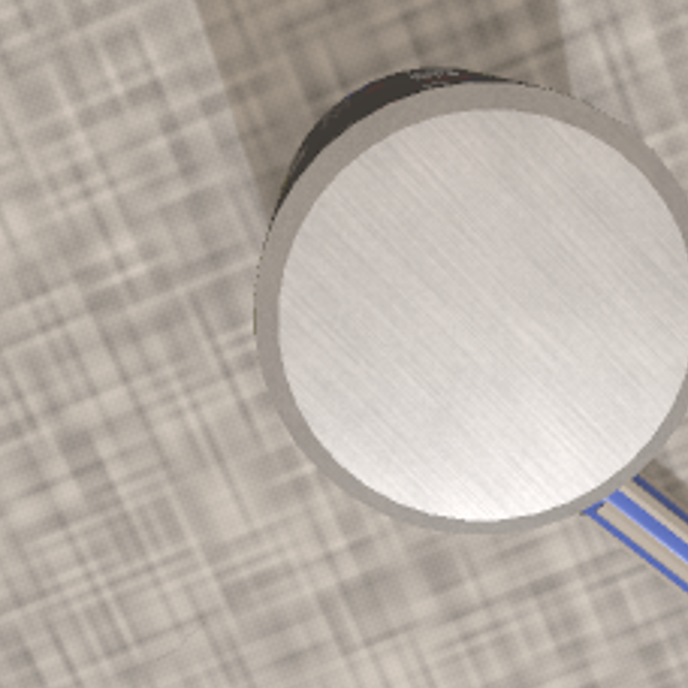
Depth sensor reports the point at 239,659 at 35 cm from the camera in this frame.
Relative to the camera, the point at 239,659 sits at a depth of 35 cm.
